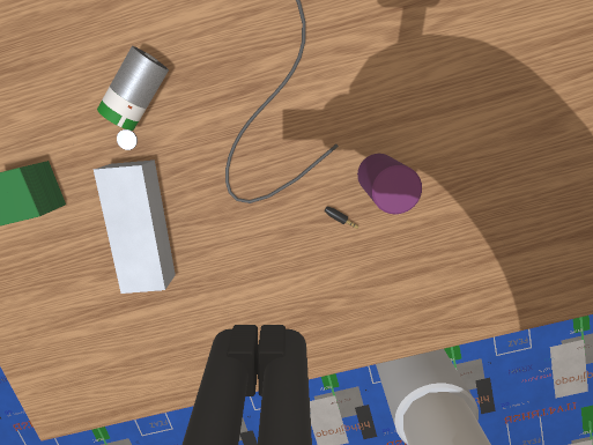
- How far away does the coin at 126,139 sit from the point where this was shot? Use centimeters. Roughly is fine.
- Maybe 37 cm.
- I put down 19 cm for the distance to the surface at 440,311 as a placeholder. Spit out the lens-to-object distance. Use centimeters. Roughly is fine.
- The camera is 43 cm from the surface at 440,311.
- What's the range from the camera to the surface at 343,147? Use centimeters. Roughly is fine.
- Somewhere near 38 cm.
